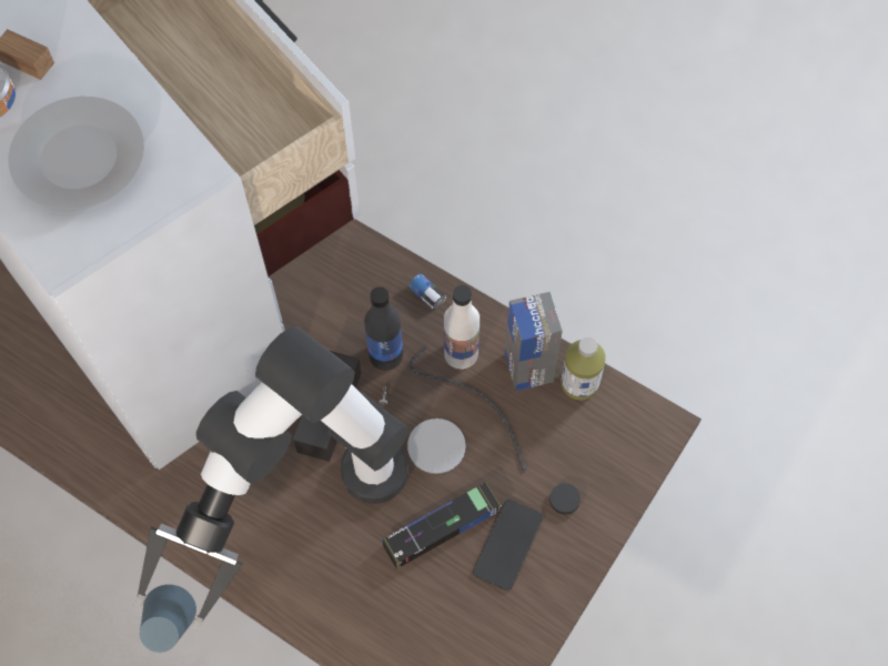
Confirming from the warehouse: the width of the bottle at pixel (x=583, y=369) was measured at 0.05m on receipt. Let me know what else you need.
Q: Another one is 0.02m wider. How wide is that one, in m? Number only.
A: 0.07
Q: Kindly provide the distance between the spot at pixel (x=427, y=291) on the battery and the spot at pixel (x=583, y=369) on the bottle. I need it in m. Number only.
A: 0.26
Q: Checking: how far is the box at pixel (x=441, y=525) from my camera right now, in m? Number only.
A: 1.64
